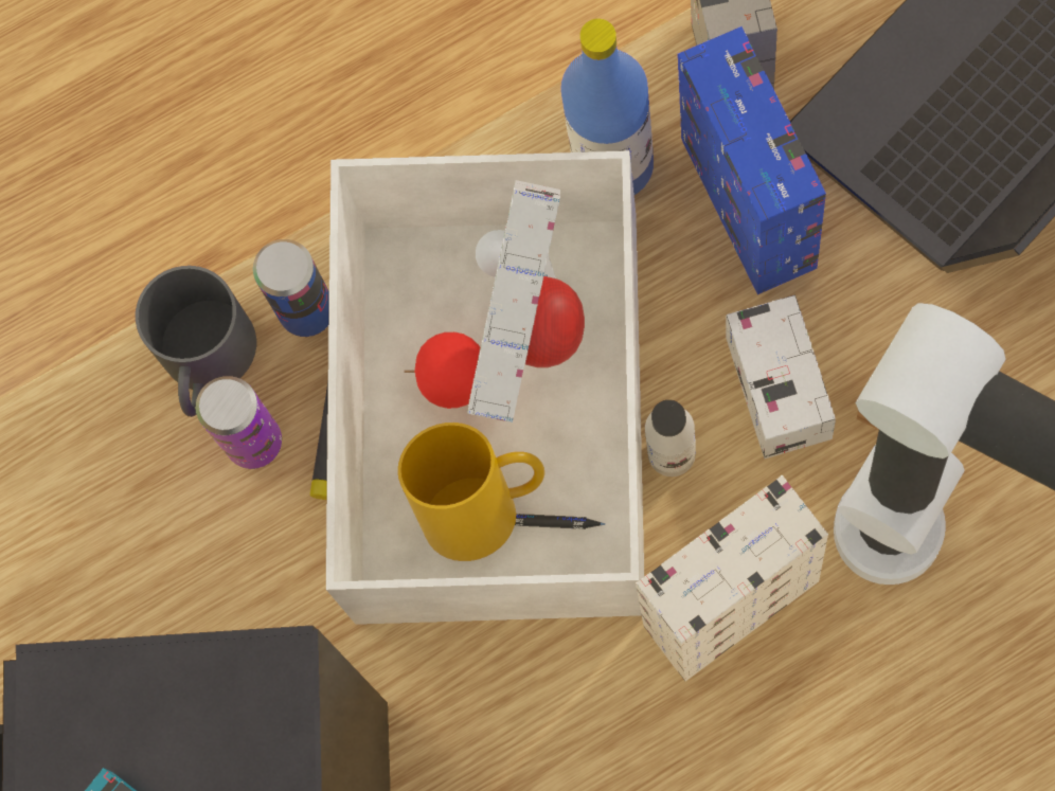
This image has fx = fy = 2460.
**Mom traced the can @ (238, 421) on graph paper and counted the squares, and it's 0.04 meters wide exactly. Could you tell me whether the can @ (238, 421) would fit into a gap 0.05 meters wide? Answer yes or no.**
yes

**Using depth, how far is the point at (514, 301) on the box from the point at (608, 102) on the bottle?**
0.15 meters

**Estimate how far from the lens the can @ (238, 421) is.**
1.65 meters

